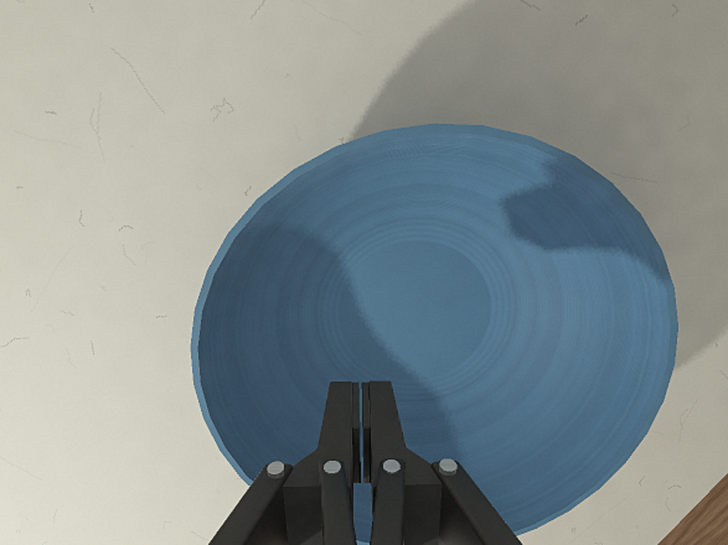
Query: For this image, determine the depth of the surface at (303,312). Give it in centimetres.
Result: 23.8 centimetres
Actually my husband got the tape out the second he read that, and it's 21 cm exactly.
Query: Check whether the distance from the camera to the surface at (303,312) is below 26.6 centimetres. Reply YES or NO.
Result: YES
